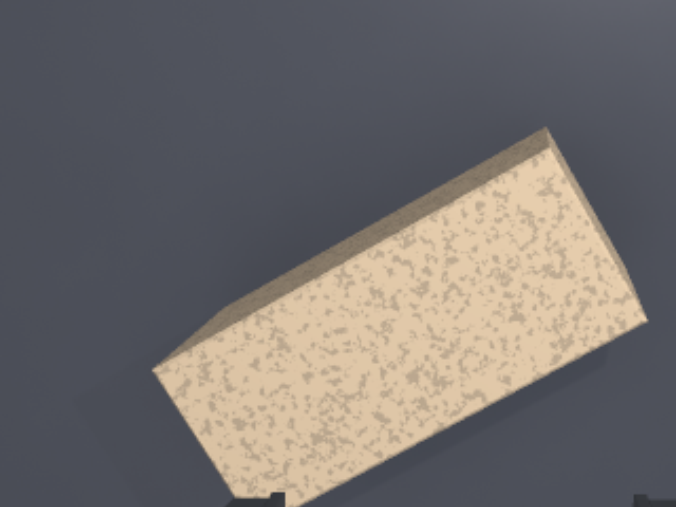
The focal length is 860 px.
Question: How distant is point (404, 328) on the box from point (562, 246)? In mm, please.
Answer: 39 mm.

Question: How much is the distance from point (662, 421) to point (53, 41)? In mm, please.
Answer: 191 mm.

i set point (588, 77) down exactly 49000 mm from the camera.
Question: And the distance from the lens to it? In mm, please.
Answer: About 210 mm, going by the photo. Is 49000 mm a typo?

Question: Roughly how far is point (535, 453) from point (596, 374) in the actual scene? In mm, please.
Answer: 28 mm.

